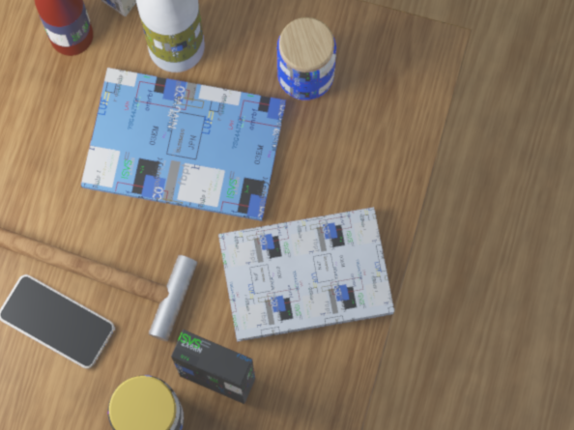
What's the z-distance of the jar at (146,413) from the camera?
6.9 feet.
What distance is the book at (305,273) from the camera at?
7.3 feet.
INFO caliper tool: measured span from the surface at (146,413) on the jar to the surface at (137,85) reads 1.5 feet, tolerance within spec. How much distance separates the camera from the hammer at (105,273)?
7.2 feet.
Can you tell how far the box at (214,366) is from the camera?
6.6 feet.
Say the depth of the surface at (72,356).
7.2 feet.
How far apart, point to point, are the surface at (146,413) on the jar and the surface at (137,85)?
1.5 feet.
